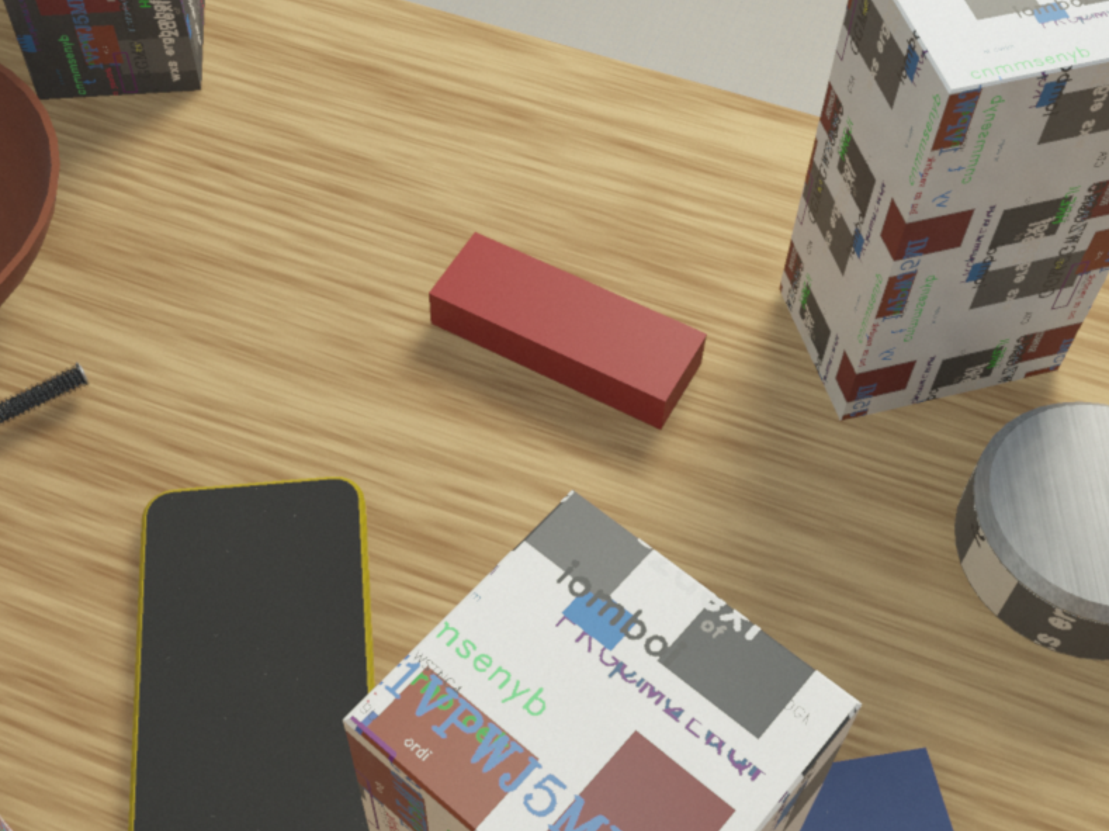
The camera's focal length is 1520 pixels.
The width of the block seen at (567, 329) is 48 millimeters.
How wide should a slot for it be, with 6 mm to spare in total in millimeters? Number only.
54

